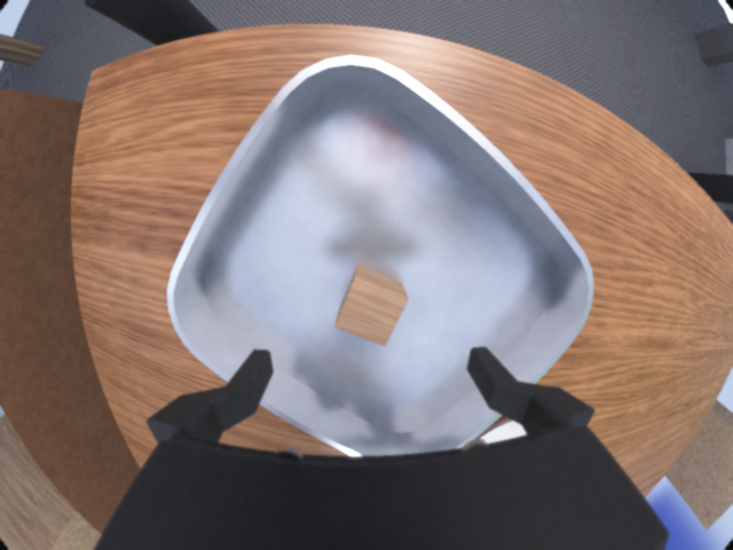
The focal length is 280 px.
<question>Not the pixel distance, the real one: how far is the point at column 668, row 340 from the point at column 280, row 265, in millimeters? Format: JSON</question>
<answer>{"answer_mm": 469}</answer>
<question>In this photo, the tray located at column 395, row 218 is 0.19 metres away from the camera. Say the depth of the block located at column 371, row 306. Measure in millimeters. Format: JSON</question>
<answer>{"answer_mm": 169}</answer>
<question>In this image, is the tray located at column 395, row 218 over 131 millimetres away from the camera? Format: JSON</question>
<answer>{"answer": true}</answer>
